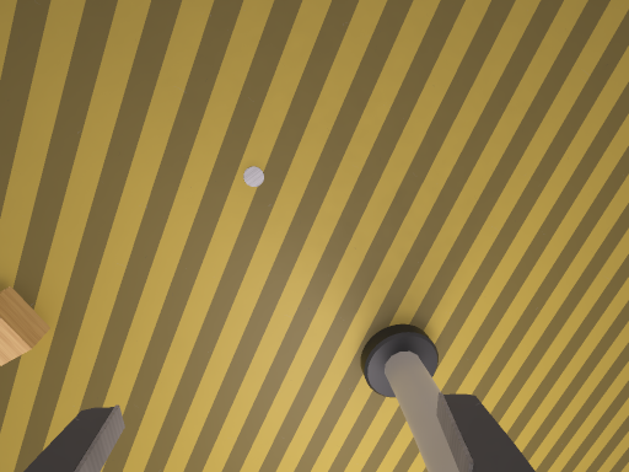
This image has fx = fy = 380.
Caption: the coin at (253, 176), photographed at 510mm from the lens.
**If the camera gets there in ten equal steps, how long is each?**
51mm

